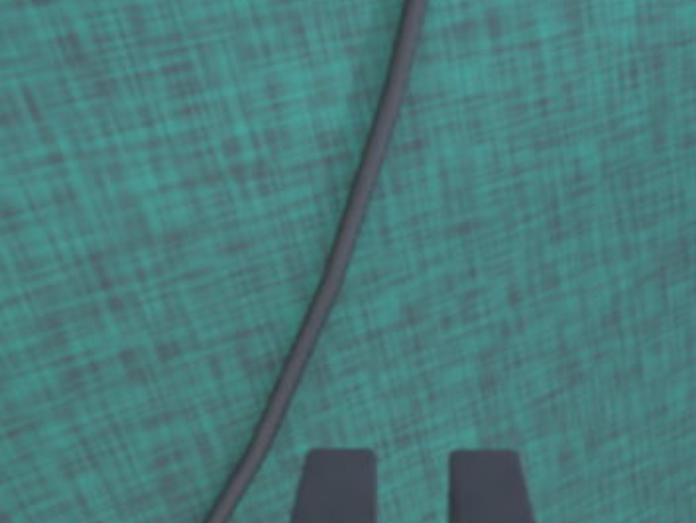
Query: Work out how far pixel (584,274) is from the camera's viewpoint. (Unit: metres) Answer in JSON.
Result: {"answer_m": 0.225}
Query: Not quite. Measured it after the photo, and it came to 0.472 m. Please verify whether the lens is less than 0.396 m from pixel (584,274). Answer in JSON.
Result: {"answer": false}
